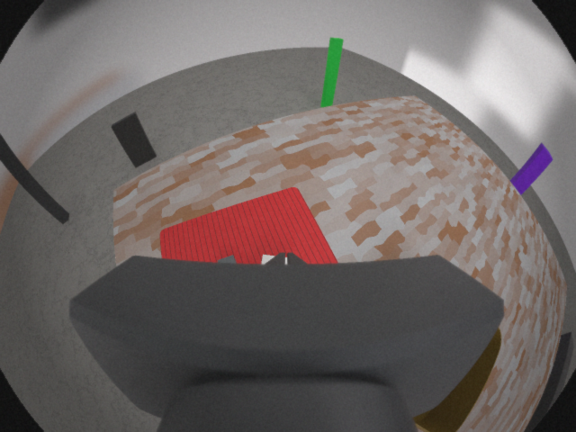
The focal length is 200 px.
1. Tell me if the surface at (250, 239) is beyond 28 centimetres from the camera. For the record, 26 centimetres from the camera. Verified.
no
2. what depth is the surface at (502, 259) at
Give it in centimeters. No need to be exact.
~24 centimetres
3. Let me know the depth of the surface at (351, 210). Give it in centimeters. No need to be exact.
~29 centimetres
